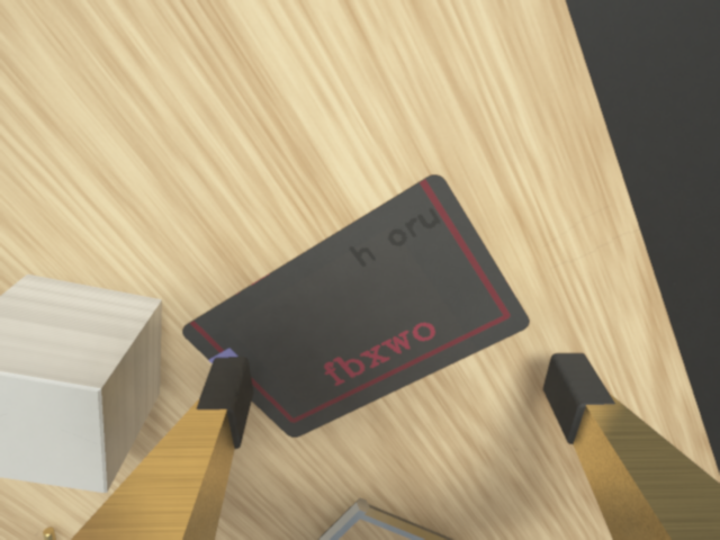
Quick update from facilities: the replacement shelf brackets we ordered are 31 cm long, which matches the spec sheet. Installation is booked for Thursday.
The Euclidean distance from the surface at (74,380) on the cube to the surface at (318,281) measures 6 cm.
